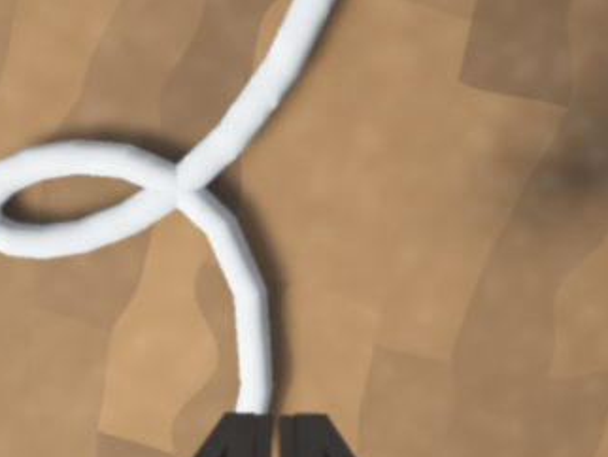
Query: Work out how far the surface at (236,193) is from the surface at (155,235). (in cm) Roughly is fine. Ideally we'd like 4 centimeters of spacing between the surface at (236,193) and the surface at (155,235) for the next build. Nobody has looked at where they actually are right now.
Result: 2 centimeters.
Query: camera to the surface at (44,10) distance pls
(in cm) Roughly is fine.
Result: 14 centimeters.
